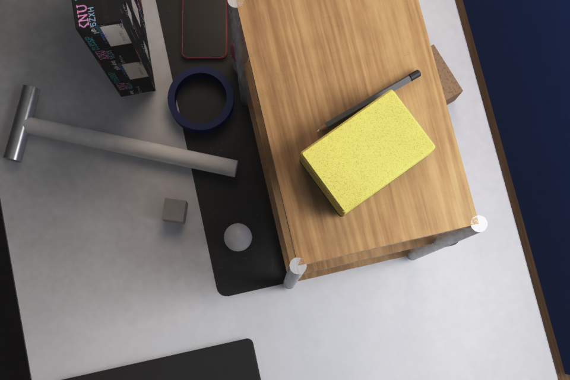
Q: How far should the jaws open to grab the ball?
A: 38 mm
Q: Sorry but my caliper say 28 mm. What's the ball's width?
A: 28 mm
